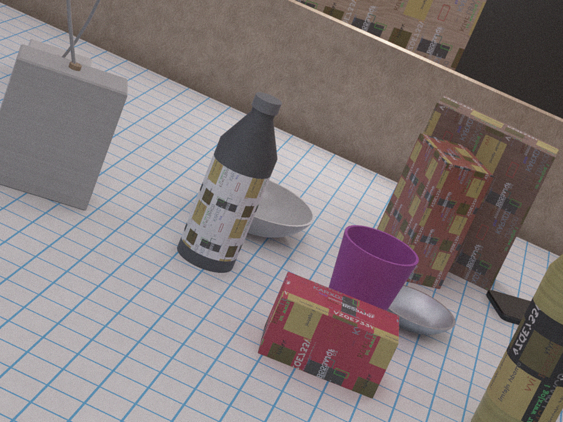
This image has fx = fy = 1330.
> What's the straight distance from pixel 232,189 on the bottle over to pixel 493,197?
42.6 cm
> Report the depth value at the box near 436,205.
161.4 cm
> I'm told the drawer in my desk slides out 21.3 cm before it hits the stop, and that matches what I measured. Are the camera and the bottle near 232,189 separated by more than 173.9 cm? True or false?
false
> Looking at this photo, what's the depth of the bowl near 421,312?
156.6 cm
